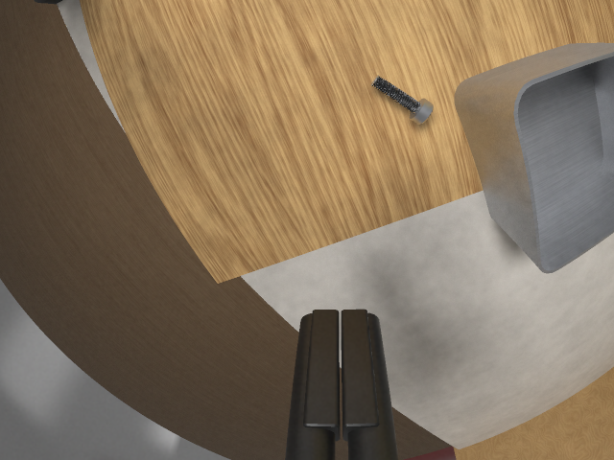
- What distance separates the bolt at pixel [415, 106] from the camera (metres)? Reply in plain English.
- 0.133m or so.
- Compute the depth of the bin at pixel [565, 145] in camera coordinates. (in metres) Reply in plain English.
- I'd estimate 0.13m.
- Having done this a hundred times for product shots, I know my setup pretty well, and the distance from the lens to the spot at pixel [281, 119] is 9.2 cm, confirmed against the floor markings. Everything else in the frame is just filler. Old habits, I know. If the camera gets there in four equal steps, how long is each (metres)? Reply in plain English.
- That would be 0.023m.
